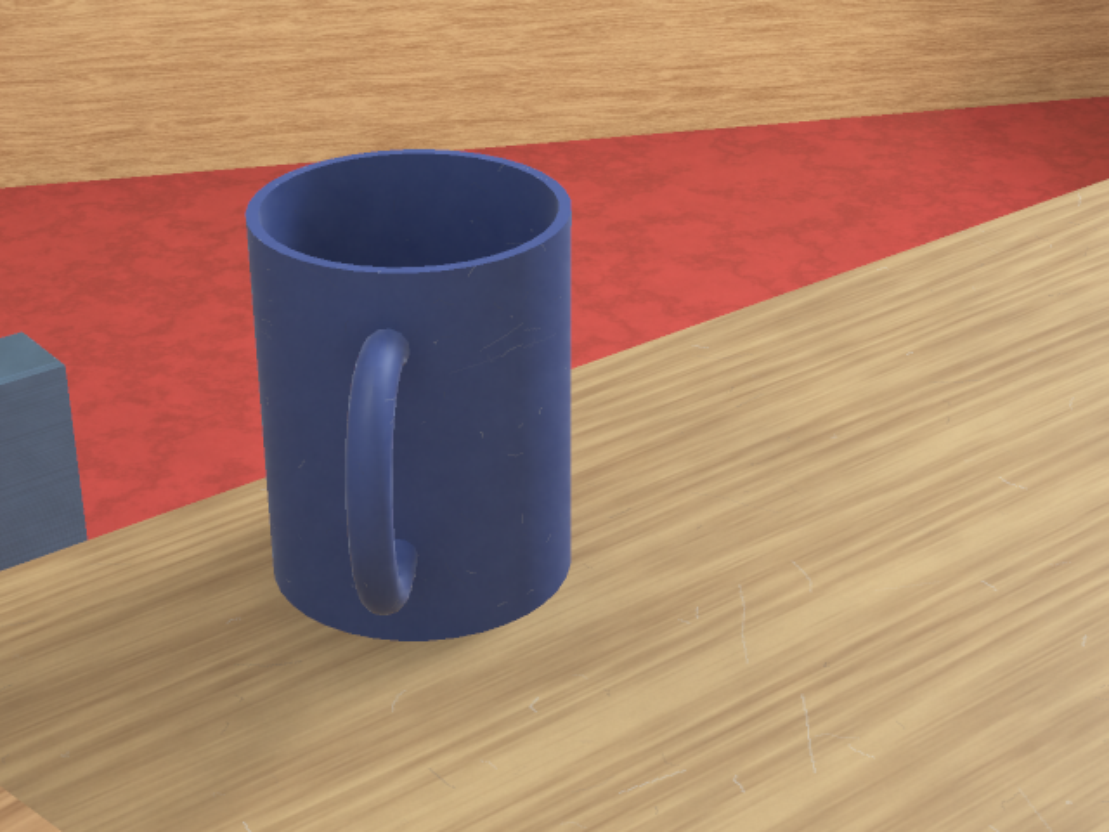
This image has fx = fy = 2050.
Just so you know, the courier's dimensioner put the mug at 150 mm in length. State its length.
150 mm
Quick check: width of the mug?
91 mm
